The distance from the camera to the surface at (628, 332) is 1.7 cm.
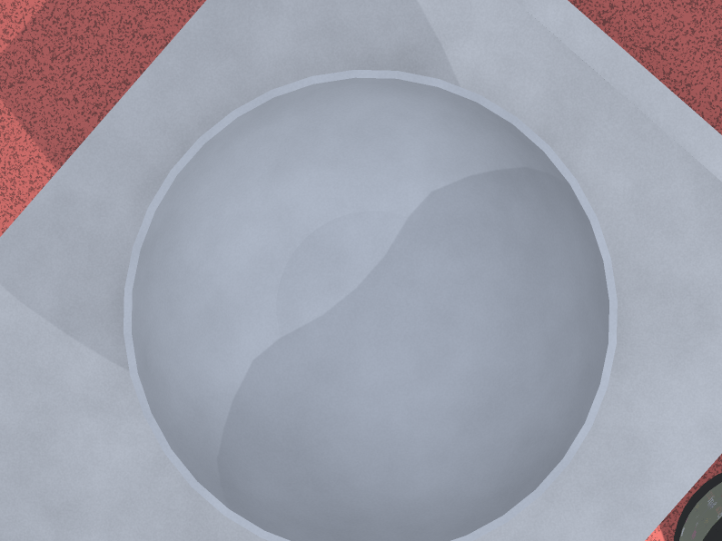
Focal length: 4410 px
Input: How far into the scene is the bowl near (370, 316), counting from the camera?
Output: 1.71 meters
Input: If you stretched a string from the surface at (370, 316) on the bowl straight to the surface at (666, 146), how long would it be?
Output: 0.13 meters
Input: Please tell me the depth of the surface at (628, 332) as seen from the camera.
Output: Roughly 1.71 meters. The 1.7 cm figure must have the wrong number or unit.
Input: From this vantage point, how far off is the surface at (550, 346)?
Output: 1.68 meters
